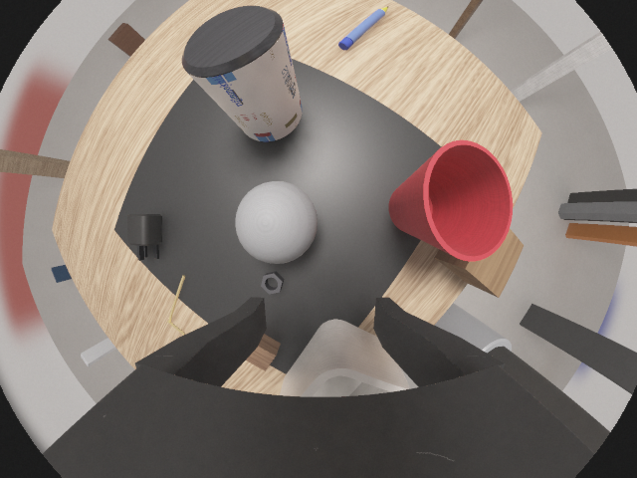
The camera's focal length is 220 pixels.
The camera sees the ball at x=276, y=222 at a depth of 0.14 m.
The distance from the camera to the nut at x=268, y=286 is 0.21 m.
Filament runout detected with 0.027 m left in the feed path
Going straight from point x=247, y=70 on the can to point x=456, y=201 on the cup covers 0.18 m.
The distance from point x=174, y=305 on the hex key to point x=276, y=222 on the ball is 0.19 m.
